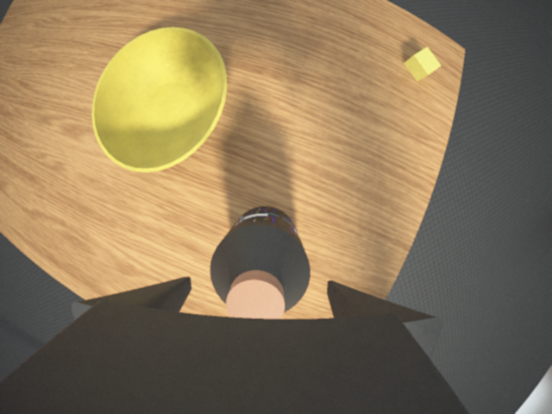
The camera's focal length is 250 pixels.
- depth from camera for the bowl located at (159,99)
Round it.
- 24 cm
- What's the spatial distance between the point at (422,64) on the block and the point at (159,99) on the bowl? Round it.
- 29 cm
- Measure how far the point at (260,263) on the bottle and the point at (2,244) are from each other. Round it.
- 251 cm
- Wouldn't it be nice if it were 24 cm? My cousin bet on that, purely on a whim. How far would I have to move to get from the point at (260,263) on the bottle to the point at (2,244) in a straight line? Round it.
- 251 cm
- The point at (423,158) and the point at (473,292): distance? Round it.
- 164 cm
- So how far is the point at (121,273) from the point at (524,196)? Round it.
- 216 cm
